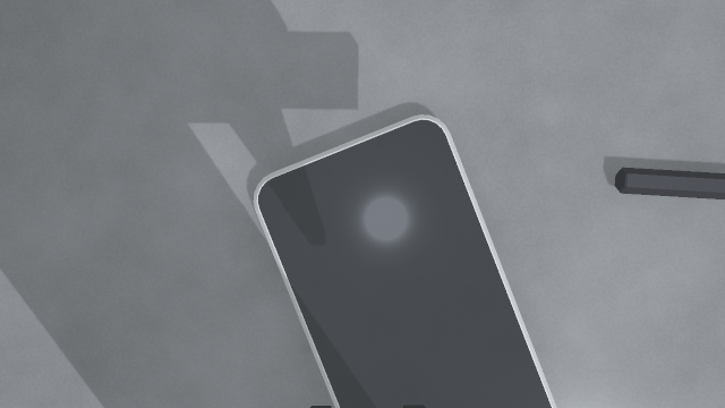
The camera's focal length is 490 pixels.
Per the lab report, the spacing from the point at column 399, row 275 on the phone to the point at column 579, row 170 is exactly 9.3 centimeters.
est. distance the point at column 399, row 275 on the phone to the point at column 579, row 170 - 9.3 centimeters
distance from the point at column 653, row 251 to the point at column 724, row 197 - 3.6 centimeters
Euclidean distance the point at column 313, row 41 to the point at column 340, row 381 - 15 centimeters
